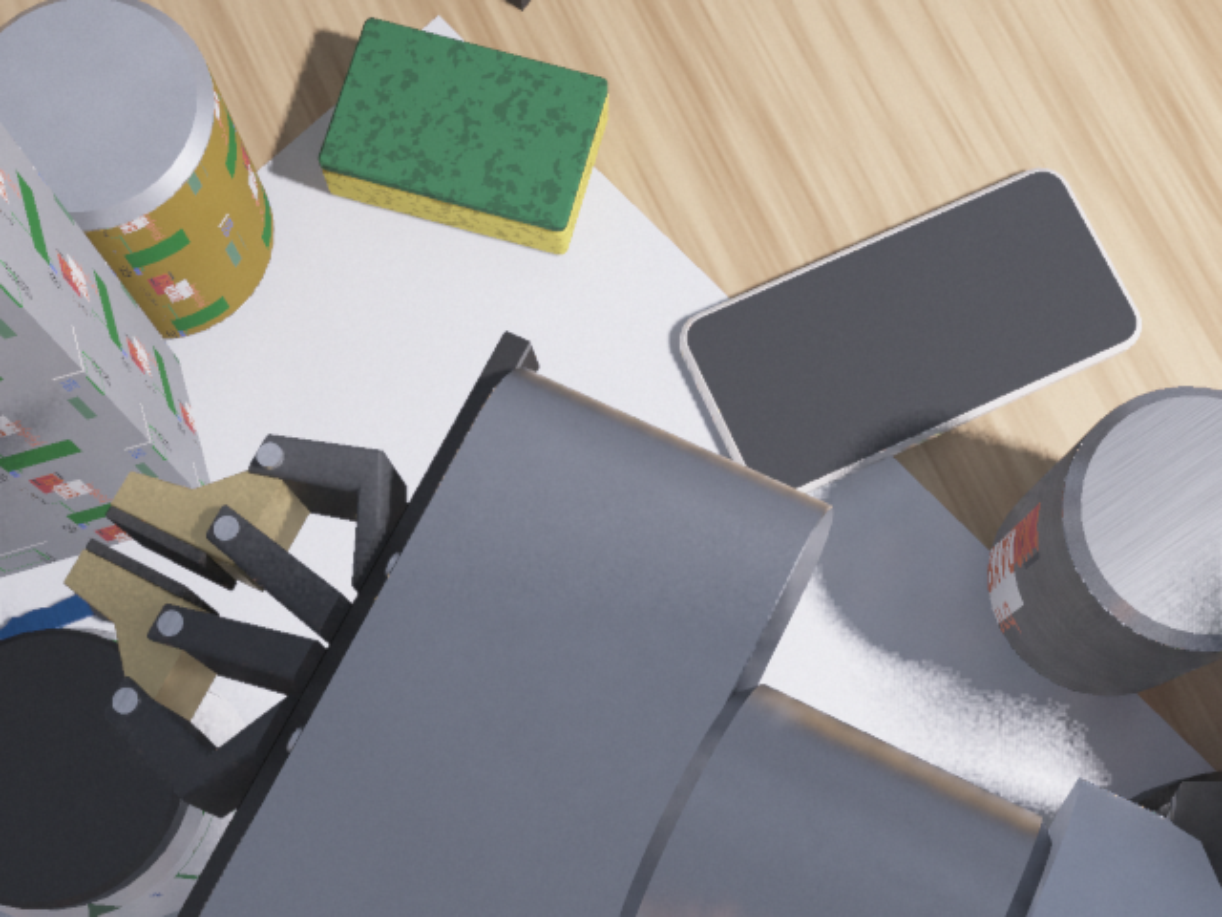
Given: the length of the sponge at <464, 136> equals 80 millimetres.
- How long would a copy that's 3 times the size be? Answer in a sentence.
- Going by the figure you gave, it's 240 millimetres.
